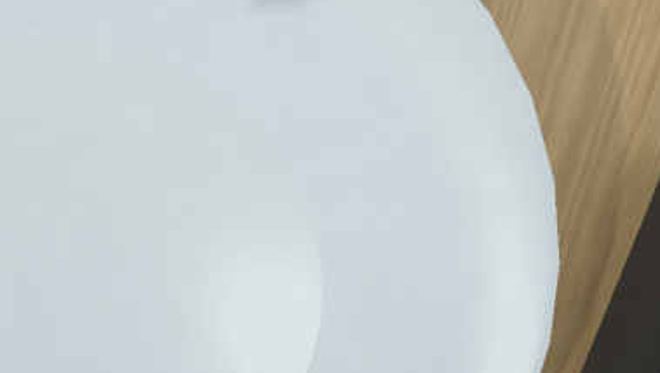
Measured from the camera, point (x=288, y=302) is 24.6cm away.
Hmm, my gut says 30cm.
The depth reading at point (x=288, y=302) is 24.6cm.
